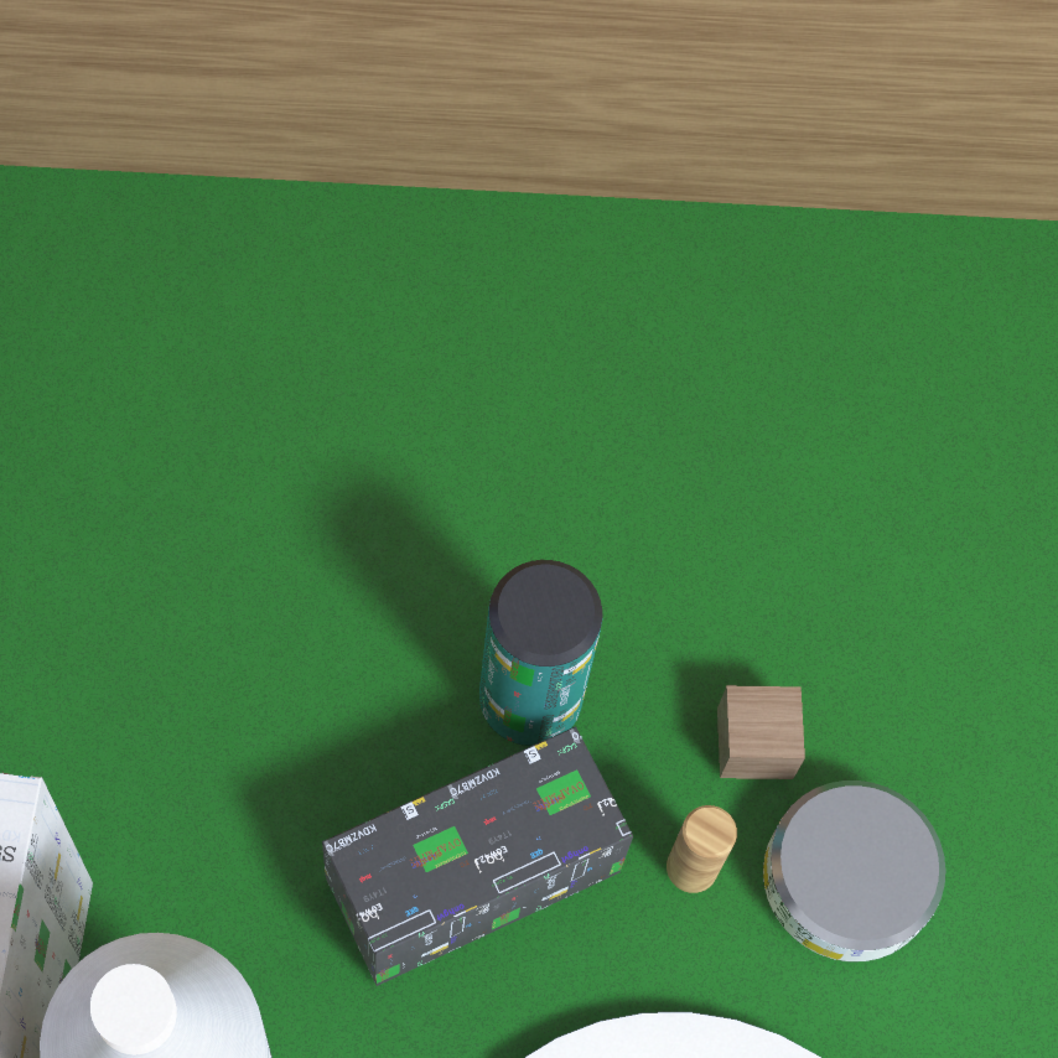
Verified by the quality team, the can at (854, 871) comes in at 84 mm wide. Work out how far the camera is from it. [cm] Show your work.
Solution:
True size ≈ 8.4 cm (given)
Endpoints: (790, 807), (916, 933)
Size in pixels = √((916 − 790)² + (933 − 807)²) = 178 px
Focal length ≈ 2370 px
Distance = focal length × true size ÷ size in pixels = 2370 × 8.4 ÷ 178 = 111.8 cm
